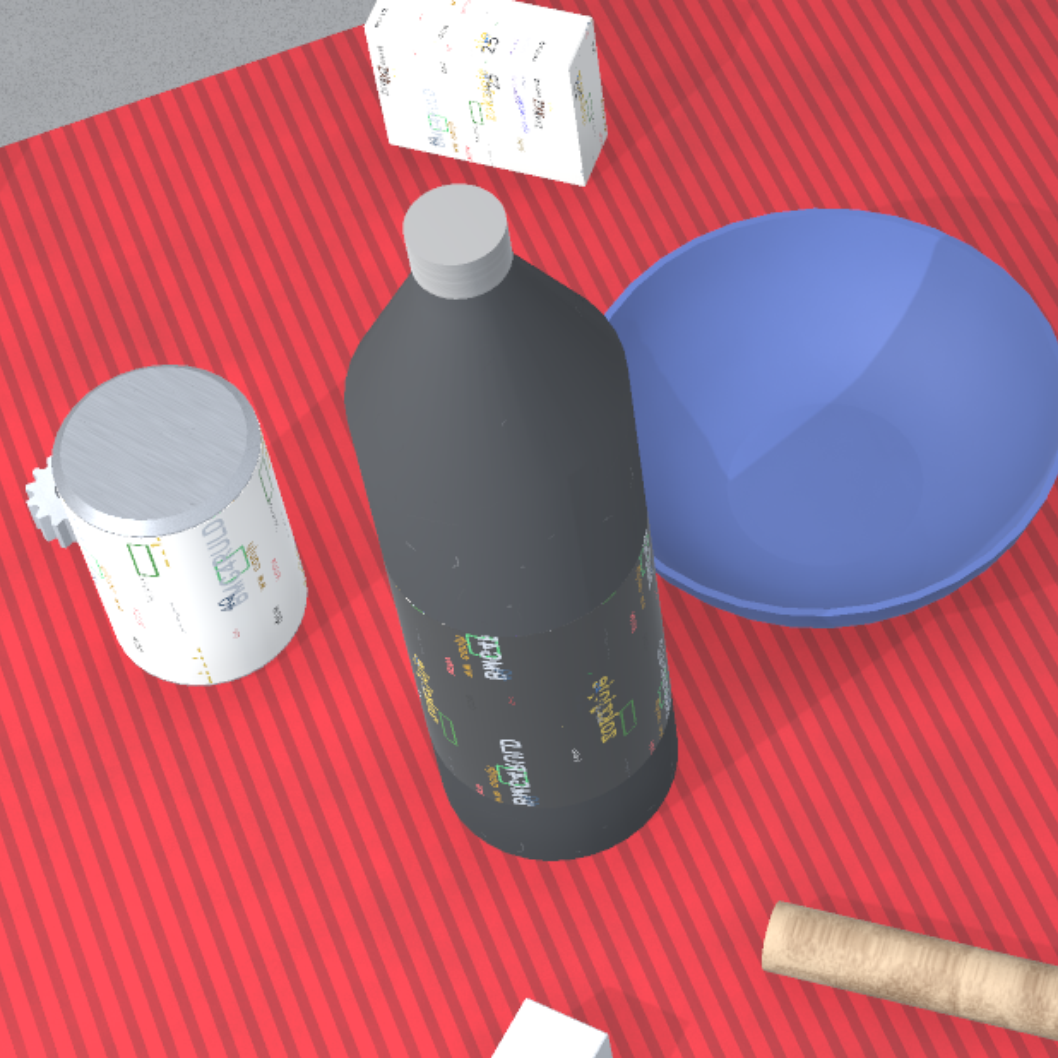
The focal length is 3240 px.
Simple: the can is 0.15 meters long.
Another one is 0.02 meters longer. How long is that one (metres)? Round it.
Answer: 0.17 meters
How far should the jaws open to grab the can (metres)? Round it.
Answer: Roughly 0.09 meters
